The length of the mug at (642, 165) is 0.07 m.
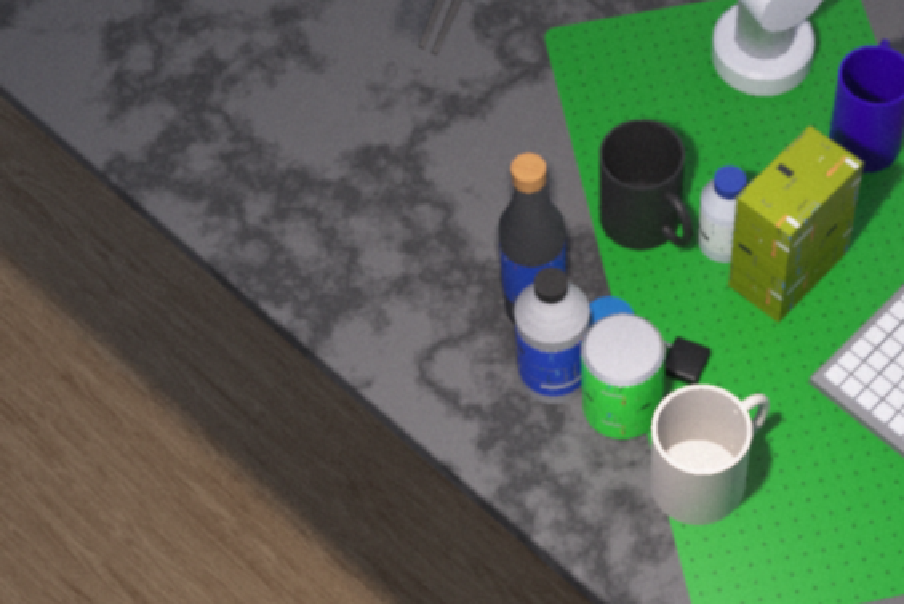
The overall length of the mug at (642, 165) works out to 0.07 m.
